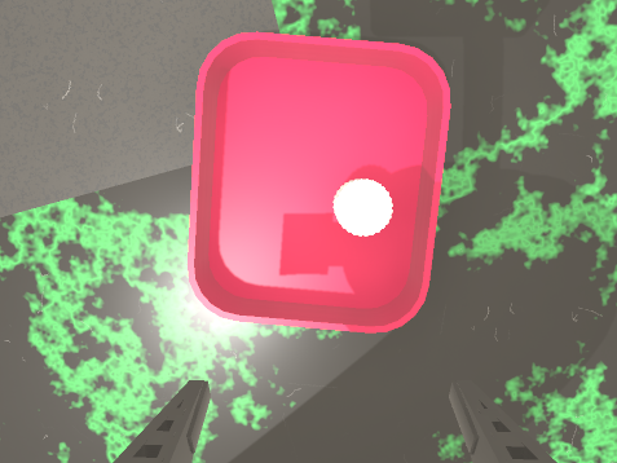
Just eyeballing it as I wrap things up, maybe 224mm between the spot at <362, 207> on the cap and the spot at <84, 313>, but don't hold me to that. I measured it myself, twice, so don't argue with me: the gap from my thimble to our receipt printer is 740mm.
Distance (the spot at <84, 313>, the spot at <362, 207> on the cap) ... 148mm
